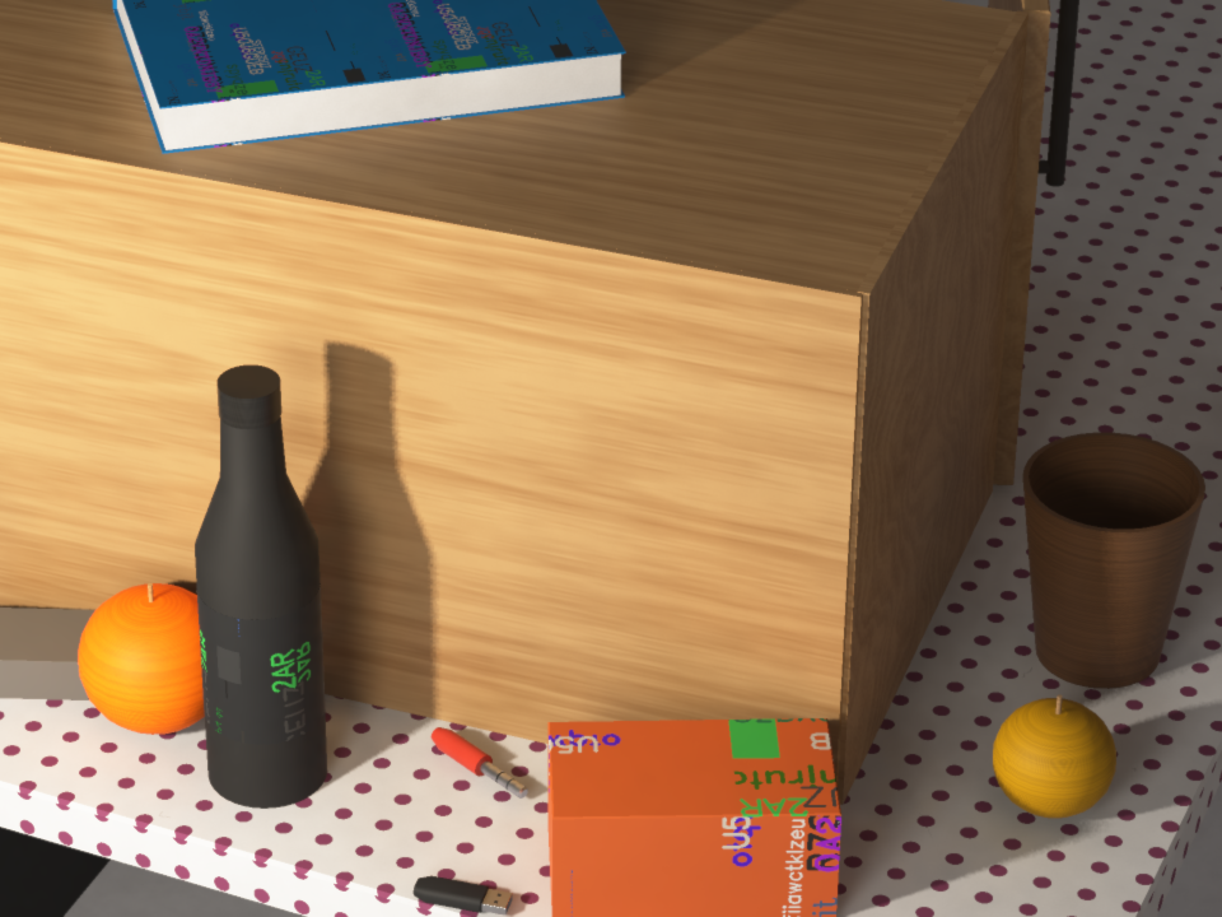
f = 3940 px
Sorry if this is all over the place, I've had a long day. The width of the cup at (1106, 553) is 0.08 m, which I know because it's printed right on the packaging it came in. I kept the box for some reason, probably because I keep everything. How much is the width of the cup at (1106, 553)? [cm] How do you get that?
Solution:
Real size ~ 8.0 cm (from the question)
No estimate is needed, so the answer is 8.0 cm.
